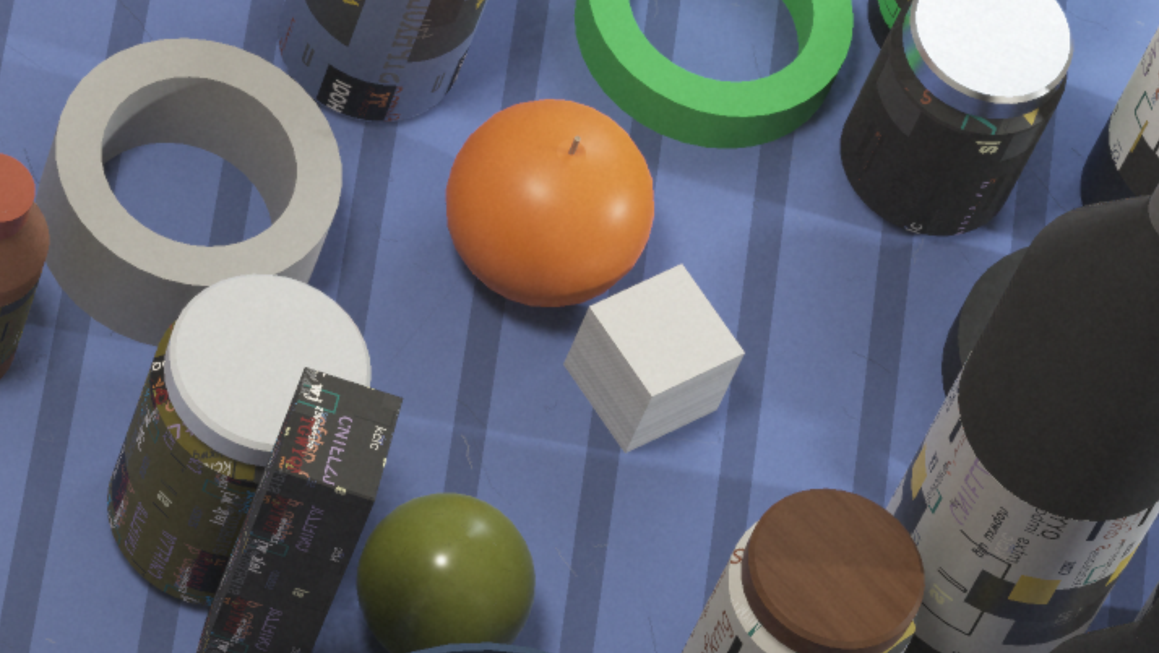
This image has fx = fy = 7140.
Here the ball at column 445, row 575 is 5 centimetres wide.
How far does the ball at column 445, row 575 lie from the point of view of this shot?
201 centimetres from the camera.
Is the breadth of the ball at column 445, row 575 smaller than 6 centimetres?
yes
